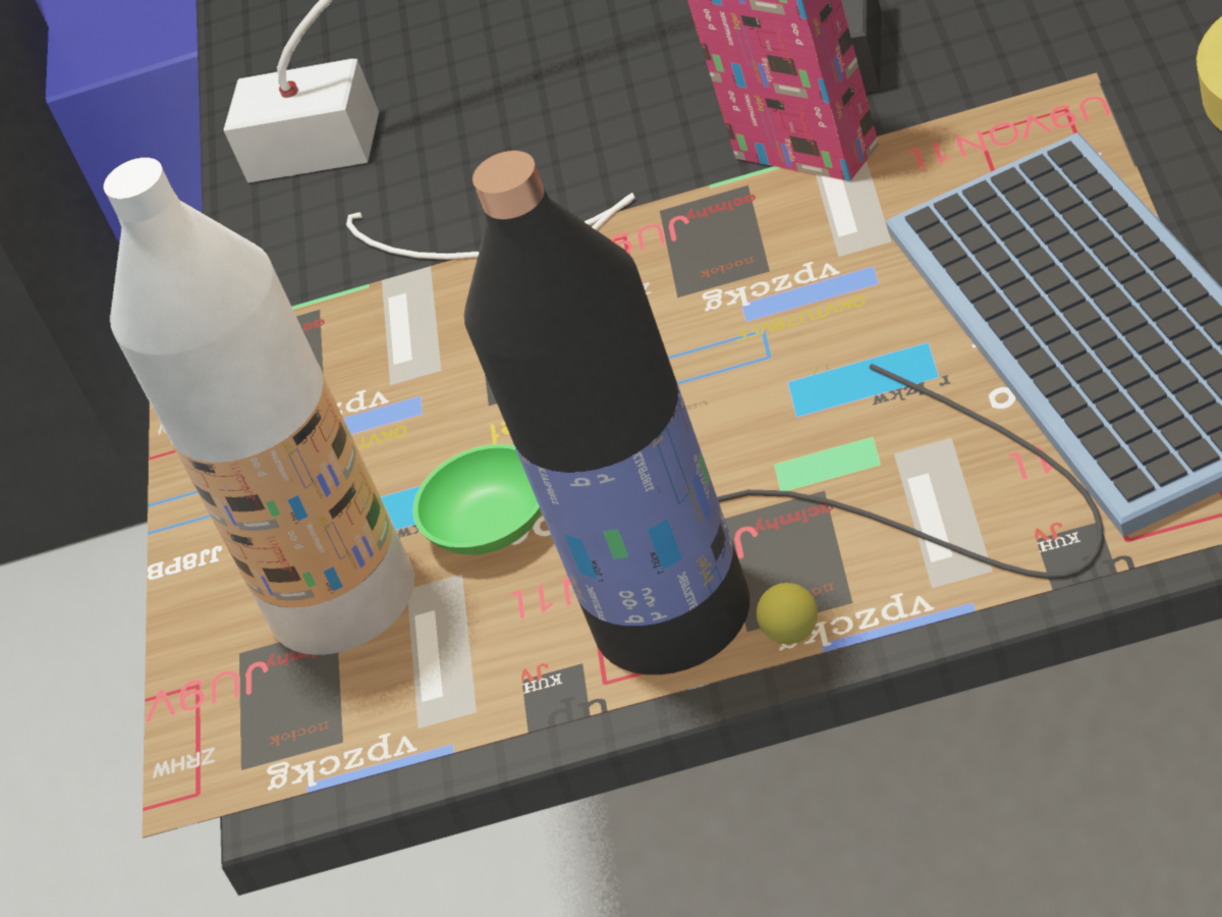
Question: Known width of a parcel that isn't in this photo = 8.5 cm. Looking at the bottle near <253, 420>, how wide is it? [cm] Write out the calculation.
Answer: Distance ≈ 143.5 cm
Opposite edges: (169, 438), (319, 367)
Span in the image = √((319 − 169)² + (438 − 367)²) = 166 px
Focal length ≈ 2750 px
Physical span = distance × span in the image / focal length = 143.5 × 166 / 2750 = 8.7 cm
